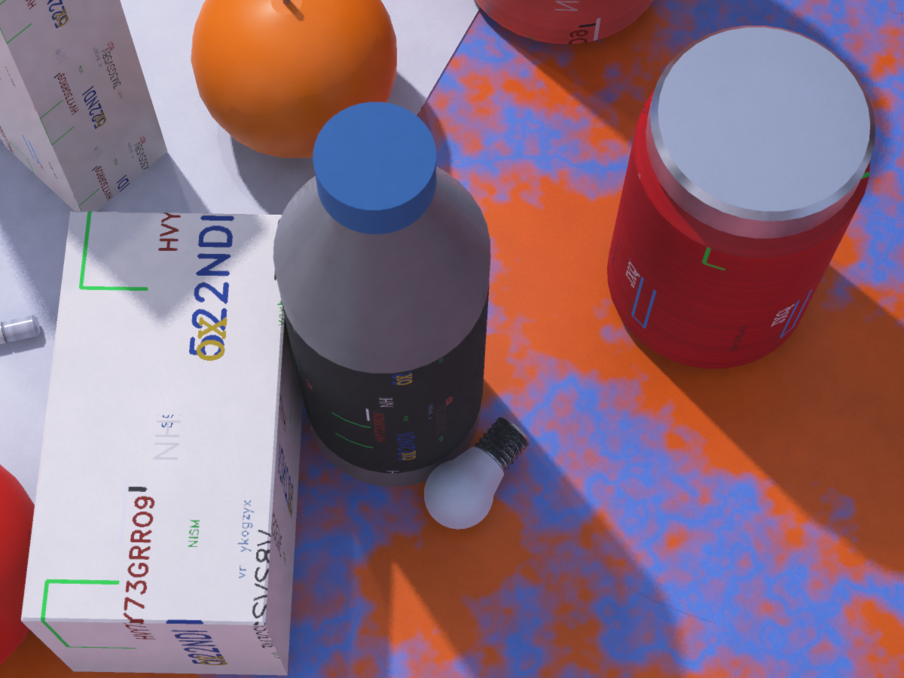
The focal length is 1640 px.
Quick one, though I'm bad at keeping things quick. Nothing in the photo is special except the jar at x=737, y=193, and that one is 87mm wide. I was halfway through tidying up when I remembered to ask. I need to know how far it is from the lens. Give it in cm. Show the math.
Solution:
Physical span = 8.7 cm (given)
Edge pixels: (632, 144), (837, 247)
Span in pixels = √((837 - 632)² + (247 - 144)²) = 229 px
Depth = focal length · physical span / span in pixels = 1640 · 8.7 / 229 = 62.3 cm
